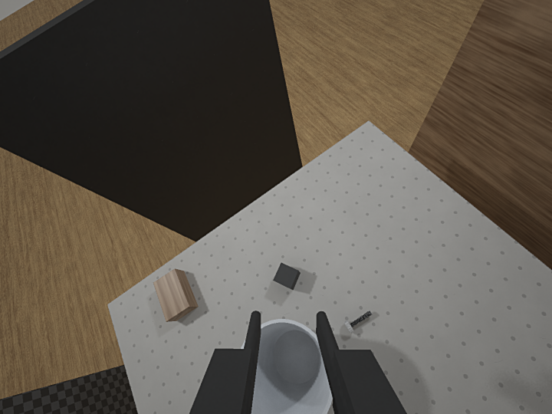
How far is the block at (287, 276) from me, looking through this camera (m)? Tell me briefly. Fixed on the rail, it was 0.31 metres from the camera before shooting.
The block at (287, 276) sits 0.31 metres from the camera.
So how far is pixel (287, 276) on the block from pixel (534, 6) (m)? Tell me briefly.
The 3D distance between pixel (287, 276) on the block and pixel (534, 6) comes to 0.469 metres.
